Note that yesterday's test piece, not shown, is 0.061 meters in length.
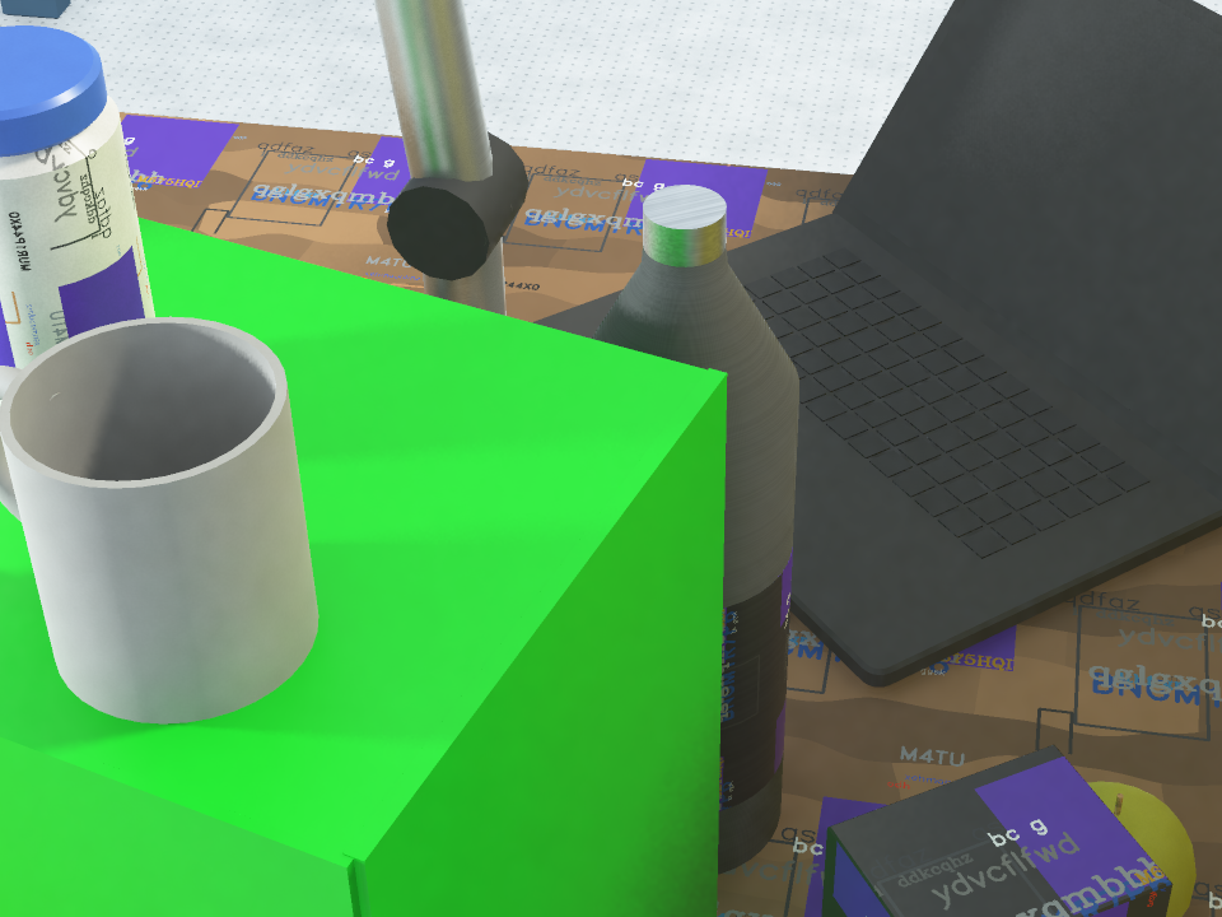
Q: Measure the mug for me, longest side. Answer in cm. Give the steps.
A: Depth ≈ 62.0 cm
Edges: (97, 327), (236, 709)
Size in the image = sqrt((236 - 97)^2 + (709 - 327)^2) = 407 px
Focal length ≈ 2190 px
True size = depth * size in the image / focal length = 62.0 * 407 / 2190 = 11.5 cm
